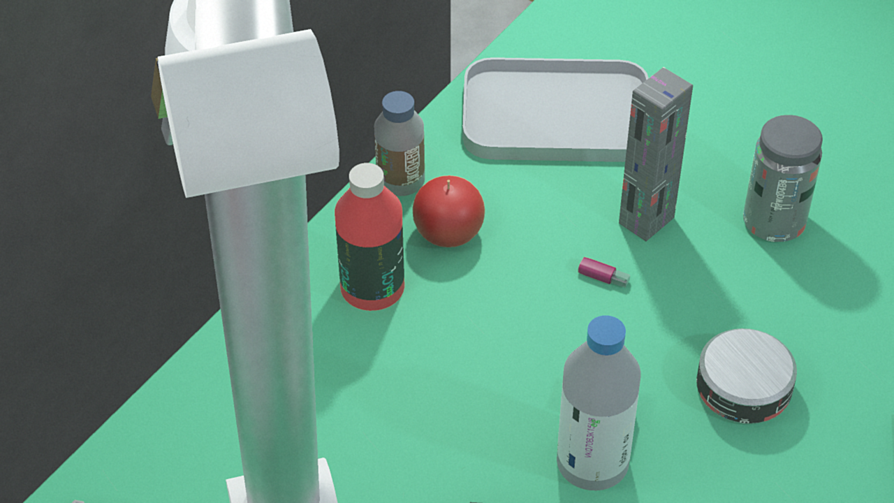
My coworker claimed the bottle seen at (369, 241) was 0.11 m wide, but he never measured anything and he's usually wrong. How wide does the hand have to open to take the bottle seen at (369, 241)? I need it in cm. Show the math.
Depth: about 153.9 cm
Opposite edges: (337, 238), (402, 235)
Span in the image = sqrt((402 - 337)^2 + (238 - 235)^2) = 65 px
Focal length: about 1720 px
Physical span = depth * span in the image / focal length = 153.9 * 65 / 1720 = 5.8 cm
